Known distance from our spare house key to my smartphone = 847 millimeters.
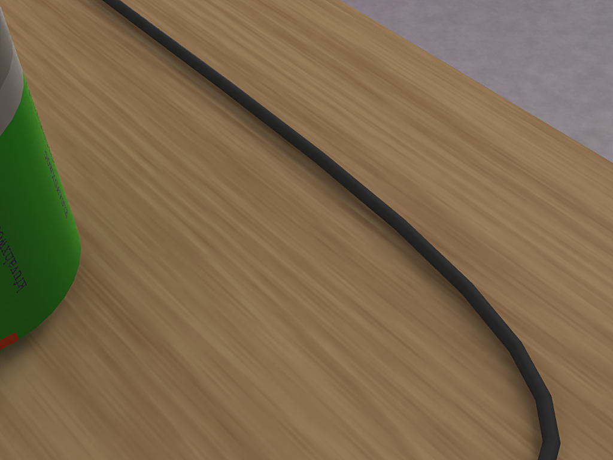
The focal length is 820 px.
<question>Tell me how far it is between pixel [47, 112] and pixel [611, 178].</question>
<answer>Approx. 177 millimeters</answer>
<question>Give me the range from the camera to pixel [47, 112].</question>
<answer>Approx. 266 millimeters</answer>
